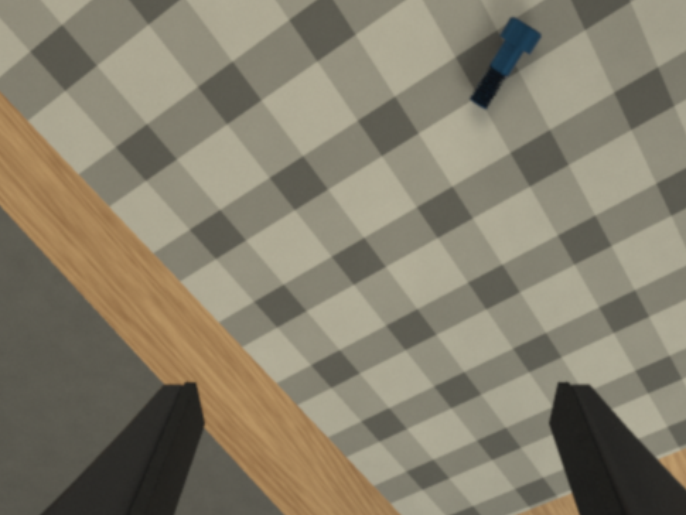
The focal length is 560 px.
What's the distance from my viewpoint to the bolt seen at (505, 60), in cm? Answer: The z-distance from the camera to the bolt seen at (505, 60) is 18 cm.
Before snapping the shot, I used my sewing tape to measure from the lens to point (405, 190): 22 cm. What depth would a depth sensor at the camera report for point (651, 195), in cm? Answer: Point (651, 195) sits 21 cm from the camera.
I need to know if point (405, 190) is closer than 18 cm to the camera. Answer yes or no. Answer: no
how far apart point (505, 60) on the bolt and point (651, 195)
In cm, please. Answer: From point (505, 60) on the bolt to point (651, 195) it is 8 cm.
